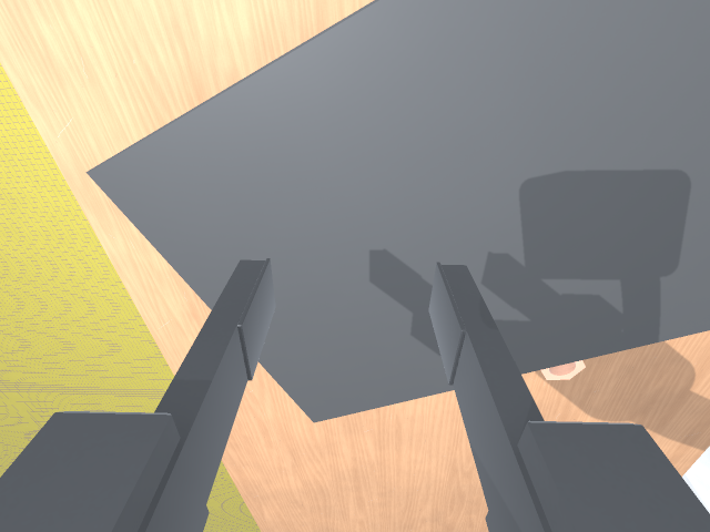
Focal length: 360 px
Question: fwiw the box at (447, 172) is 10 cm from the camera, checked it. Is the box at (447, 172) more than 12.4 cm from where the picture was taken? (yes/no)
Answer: no

